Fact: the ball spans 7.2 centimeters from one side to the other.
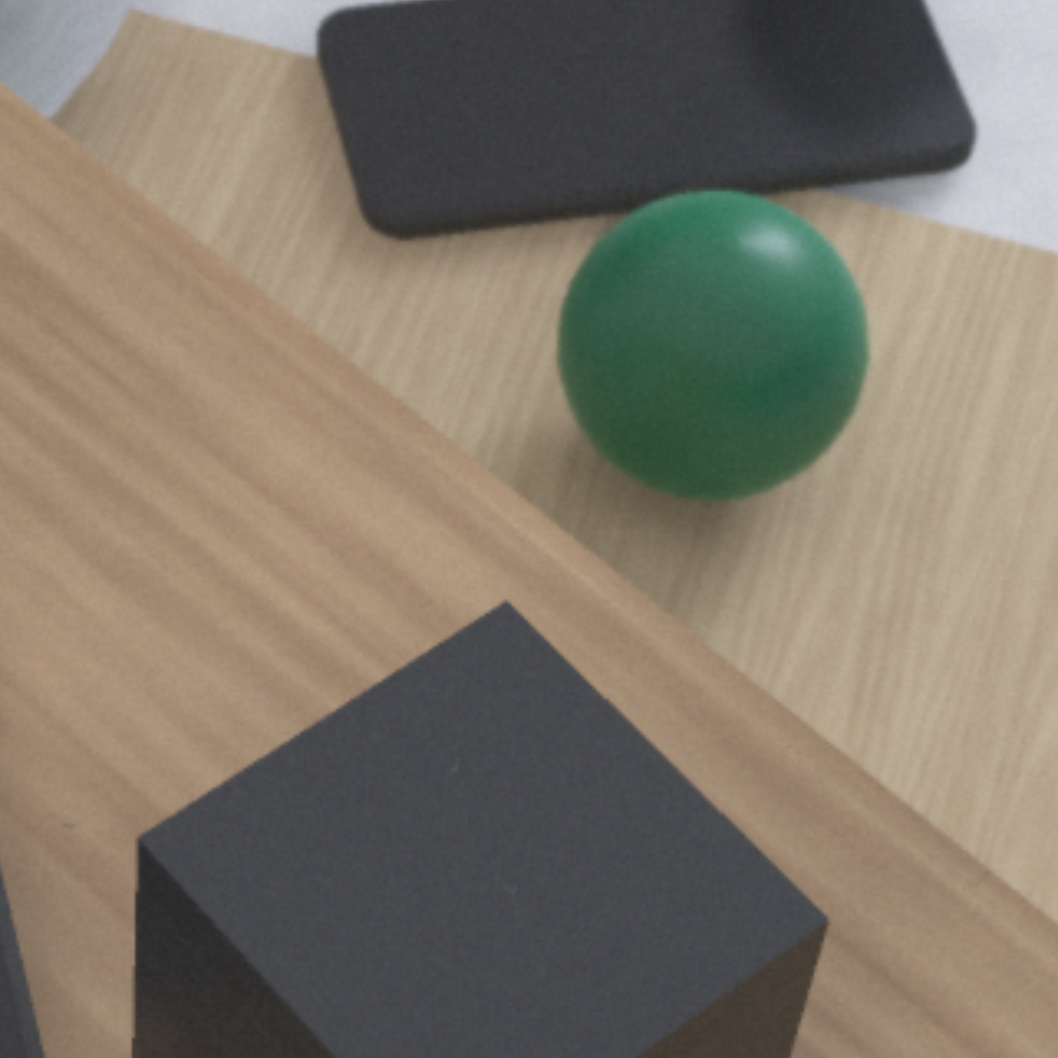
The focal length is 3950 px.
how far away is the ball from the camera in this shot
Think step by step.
Actual span = 7.2 cm (from the question)
Opposite edges: (558, 346), (868, 346)
Span in pixels = 868 - 558 = 310 px
Depth = focal length * actual span / span in pixels = 3950 * 7.2 / 310 = 91.7 cm
